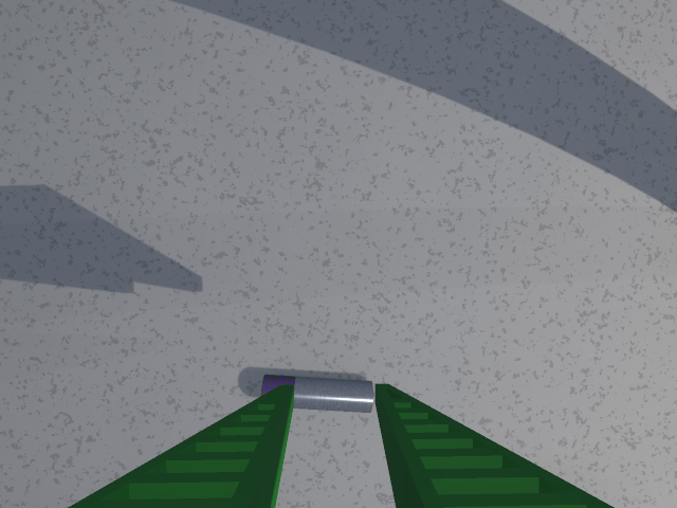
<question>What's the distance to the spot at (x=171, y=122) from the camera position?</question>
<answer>That's 25 cm.</answer>
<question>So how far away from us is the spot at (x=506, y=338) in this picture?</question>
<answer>That's 26.2 cm.</answer>
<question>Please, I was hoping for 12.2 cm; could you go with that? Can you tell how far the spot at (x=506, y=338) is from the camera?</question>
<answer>Estimated at 26.2 cm.</answer>
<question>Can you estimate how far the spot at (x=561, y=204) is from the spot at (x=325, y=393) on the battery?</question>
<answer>I'd say 18.5 cm.</answer>
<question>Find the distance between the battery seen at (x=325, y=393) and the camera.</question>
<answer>Around 24.1 cm.</answer>
